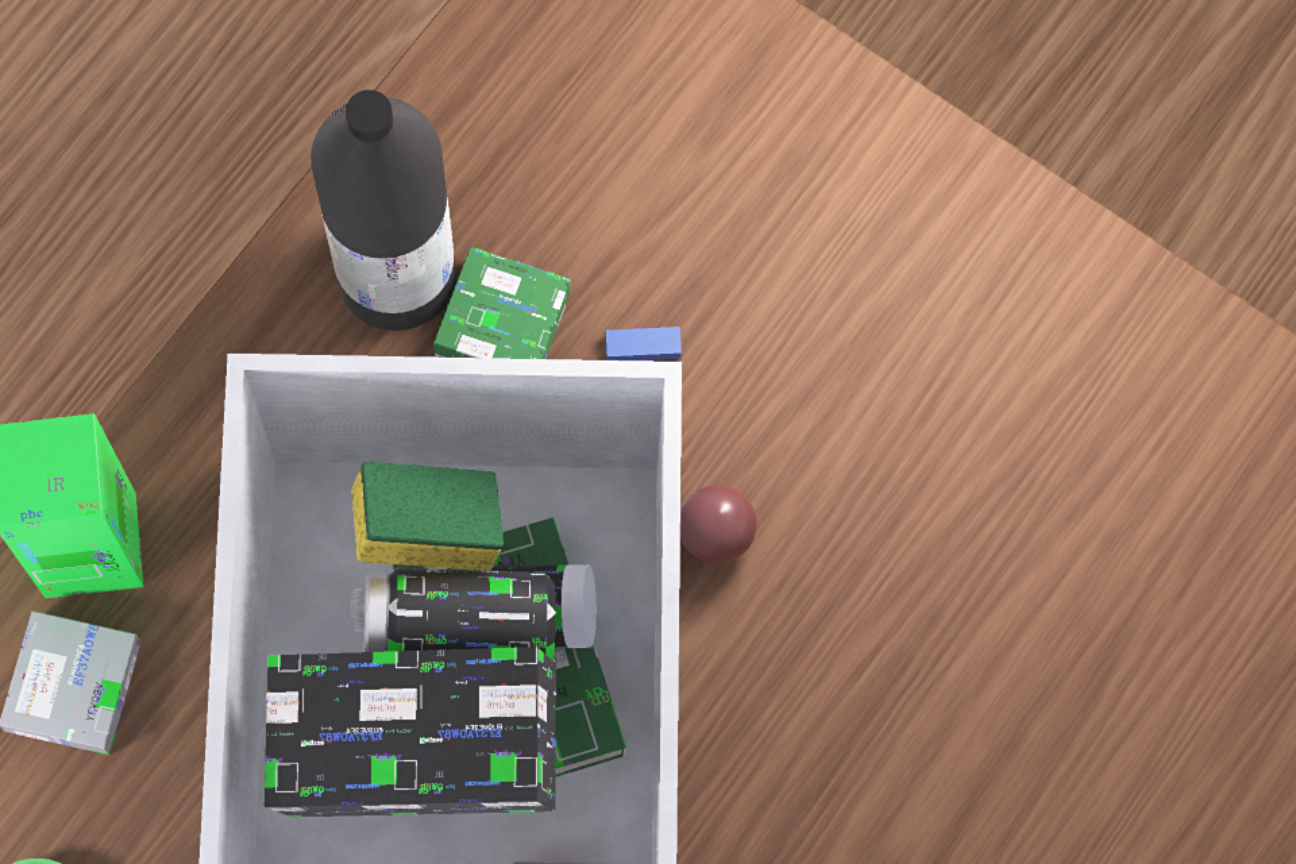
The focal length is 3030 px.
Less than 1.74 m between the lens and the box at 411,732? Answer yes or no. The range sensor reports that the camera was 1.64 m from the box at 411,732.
yes
